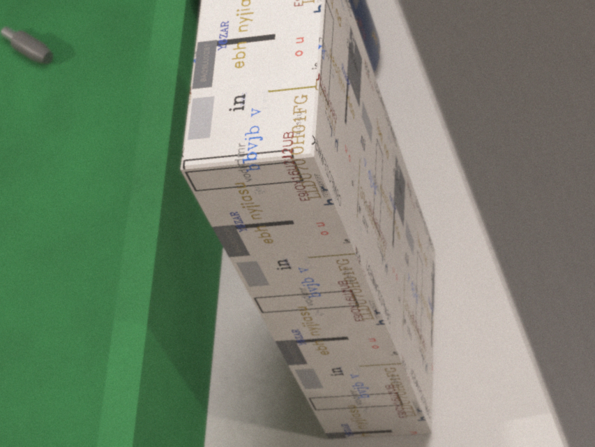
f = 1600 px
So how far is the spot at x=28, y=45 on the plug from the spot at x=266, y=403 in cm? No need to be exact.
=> approx. 23 centimeters
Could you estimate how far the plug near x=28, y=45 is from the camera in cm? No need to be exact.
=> approx. 77 centimeters
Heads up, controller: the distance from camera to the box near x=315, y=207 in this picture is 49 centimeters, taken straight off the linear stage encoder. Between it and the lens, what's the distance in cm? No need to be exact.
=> 49 centimeters
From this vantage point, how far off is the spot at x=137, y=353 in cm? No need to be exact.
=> approx. 58 centimeters
